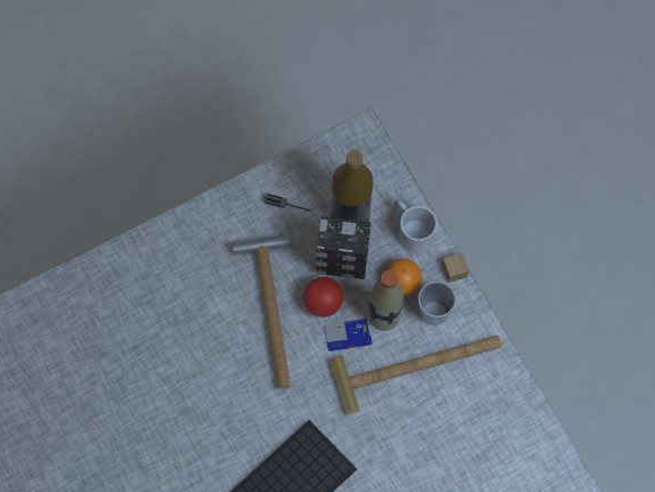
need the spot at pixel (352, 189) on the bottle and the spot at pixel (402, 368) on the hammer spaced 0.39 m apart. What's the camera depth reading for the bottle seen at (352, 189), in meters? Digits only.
3.73
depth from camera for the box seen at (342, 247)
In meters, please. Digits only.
3.76
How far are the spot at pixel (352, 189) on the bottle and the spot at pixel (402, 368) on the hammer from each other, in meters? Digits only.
0.36
